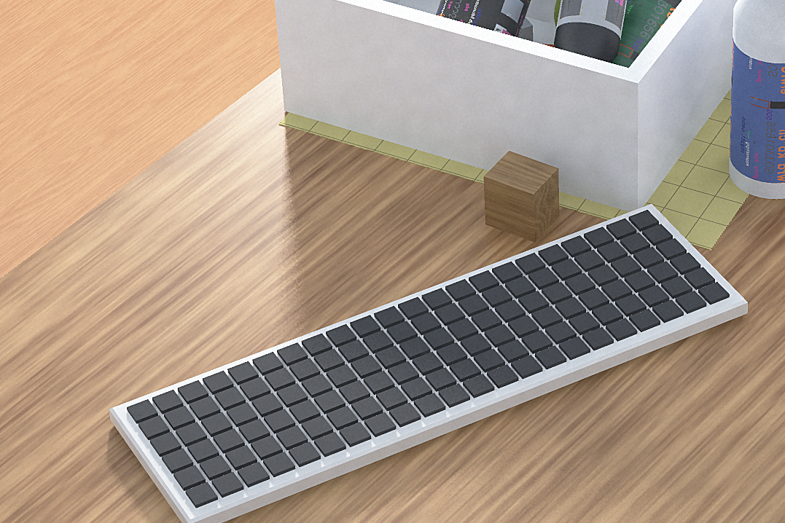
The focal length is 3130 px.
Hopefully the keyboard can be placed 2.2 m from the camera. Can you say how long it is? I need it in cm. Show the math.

Depth ≈ 216.6 cm
Endpoints: (147, 473), (699, 253)
Size in the image = sqrt((699 - 147)^2 + (473 - 253)^2) = 594 px
True size = depth * size in the image / focal length = 216.6 * 594 / 3130 = 41.1 cm
